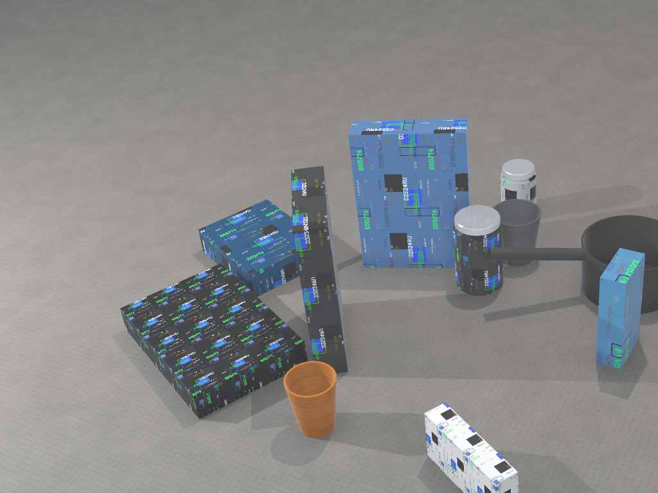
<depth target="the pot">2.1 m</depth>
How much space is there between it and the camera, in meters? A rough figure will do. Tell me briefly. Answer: 2.1 m from the camera.
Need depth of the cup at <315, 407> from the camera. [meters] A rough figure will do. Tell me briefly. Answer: 1.7 m from the camera.
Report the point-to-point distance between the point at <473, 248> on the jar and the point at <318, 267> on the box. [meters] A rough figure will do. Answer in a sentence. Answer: It comes to 0.4 m.
